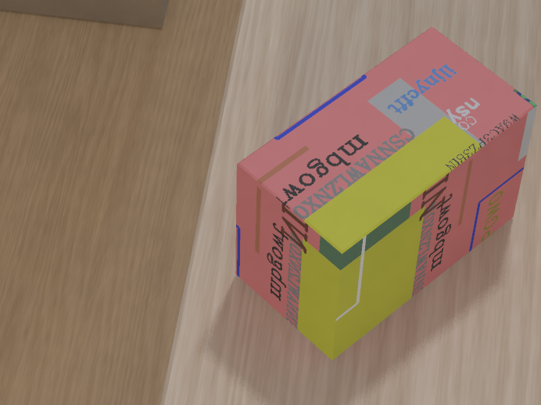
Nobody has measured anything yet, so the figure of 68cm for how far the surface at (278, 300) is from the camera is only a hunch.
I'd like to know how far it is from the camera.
It's roughly 78.8cm from the lens.
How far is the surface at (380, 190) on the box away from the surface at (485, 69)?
Looks like 8.4cm.
